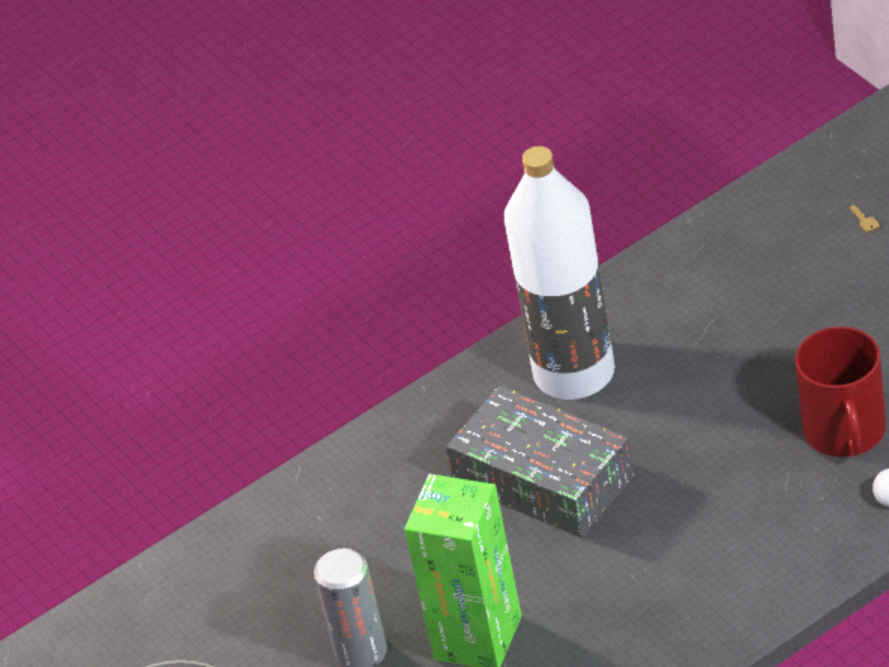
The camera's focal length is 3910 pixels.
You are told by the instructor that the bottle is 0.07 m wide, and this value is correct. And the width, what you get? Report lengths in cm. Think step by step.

Actual span ≈ 7.0 cm (from the question)
No estimate is needed, so the answer is 7.0 cm.
